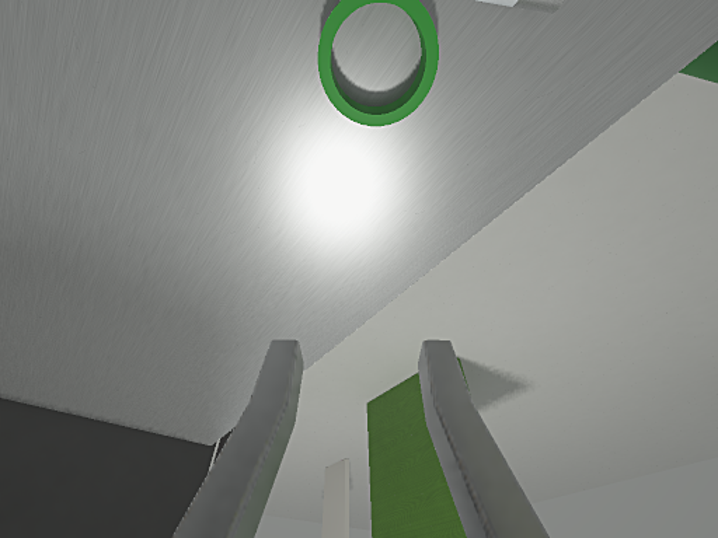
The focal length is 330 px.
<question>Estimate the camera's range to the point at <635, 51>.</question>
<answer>27.6 centimeters</answer>
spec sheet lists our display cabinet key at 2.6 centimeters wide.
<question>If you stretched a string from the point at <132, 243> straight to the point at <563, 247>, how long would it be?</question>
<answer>138.9 centimeters</answer>
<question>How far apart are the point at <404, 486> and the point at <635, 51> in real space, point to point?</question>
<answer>179.9 centimeters</answer>
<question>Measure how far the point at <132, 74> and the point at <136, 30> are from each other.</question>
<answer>3.6 centimeters</answer>
